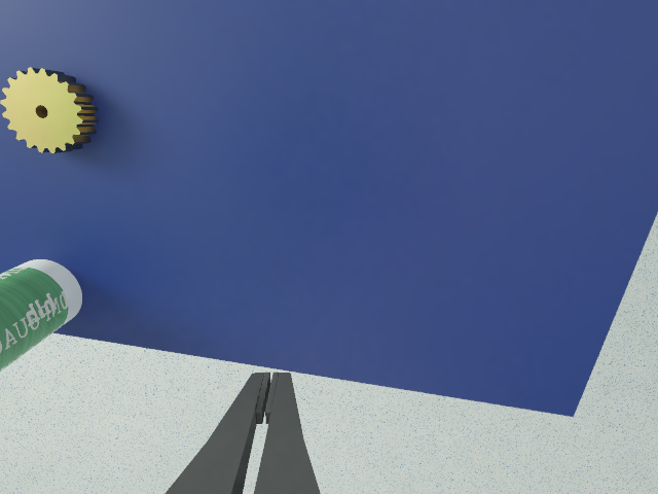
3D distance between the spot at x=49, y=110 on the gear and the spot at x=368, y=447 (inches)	53
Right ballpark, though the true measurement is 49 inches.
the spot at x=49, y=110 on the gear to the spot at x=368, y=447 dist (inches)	49
